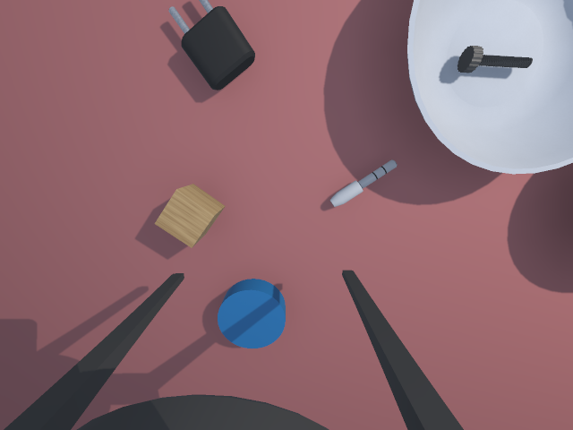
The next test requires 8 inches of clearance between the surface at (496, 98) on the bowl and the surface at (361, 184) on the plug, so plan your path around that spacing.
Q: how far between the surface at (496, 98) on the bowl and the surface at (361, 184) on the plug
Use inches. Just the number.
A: 4
